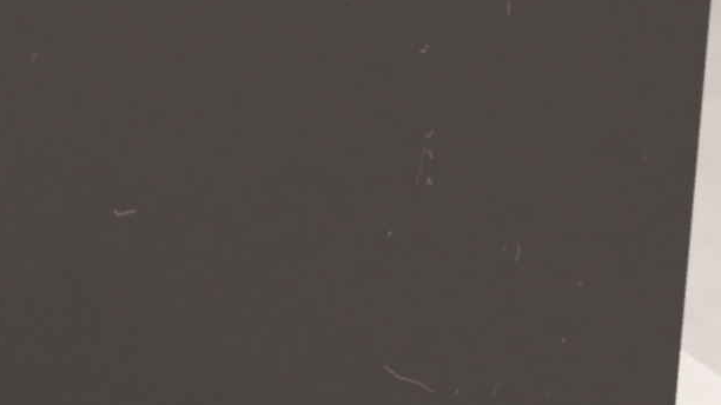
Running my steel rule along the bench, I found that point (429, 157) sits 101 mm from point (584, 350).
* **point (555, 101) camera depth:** 455 mm
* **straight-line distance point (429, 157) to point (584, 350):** 101 mm
